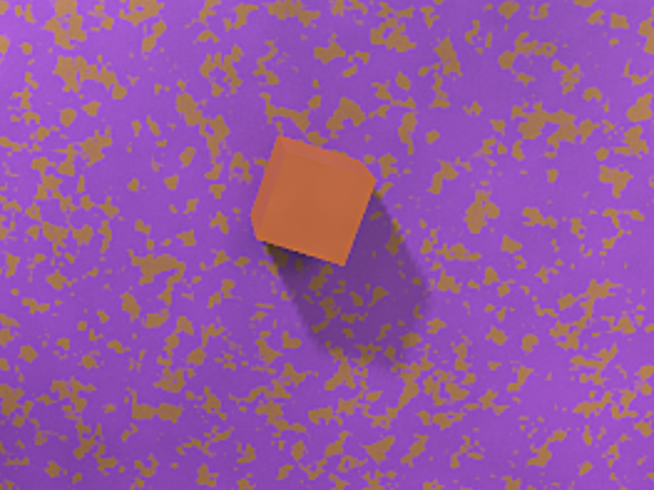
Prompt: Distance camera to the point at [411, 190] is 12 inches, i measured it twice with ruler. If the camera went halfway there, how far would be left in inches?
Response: 6 inches

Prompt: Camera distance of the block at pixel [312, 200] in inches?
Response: 10.8 inches

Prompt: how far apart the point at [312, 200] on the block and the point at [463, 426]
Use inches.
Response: 3.9 inches

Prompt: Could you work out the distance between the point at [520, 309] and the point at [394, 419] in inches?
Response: 2 inches

